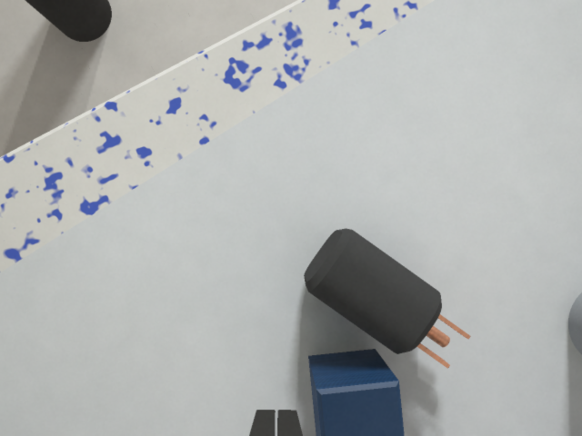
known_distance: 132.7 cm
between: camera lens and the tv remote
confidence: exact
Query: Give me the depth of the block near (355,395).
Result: 17 cm
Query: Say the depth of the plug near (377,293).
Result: 17.5 cm
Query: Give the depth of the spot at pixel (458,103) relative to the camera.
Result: 21.4 cm
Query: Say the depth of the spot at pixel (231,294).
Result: 21.2 cm
